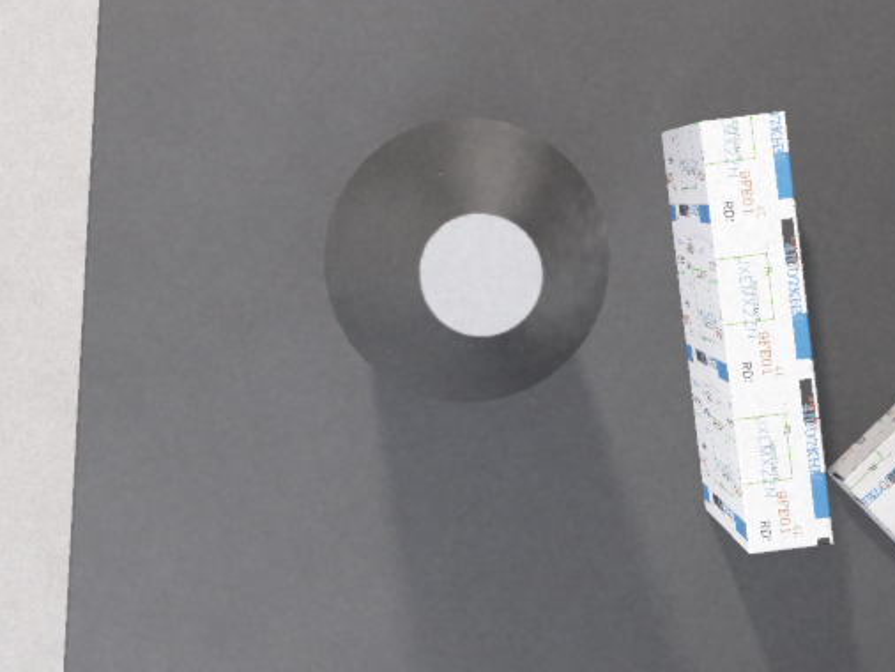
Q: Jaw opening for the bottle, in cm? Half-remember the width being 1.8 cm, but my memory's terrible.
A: 8.6 cm
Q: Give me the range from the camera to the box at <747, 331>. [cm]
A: 54.3 cm
